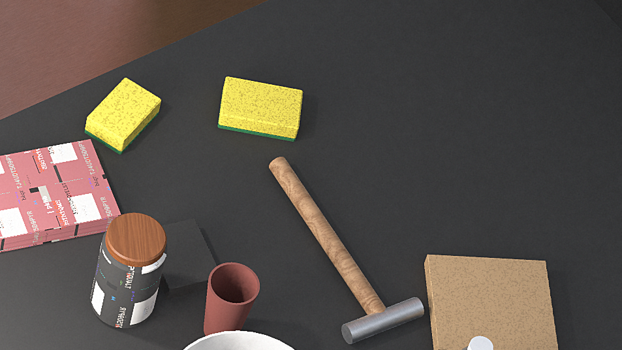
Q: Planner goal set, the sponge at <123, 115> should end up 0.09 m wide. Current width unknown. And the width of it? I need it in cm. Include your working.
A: Depth ≈ 364.8 cm
Opposite edges: (104, 99), (140, 132)
Apparent size = √((140 - 104)² + (132 - 99)²) = 49 px
Focal length ≈ 2740 px
True size = depth · apparent size / focal length = 364.8 · 49 / 2740 = 6.5 cm
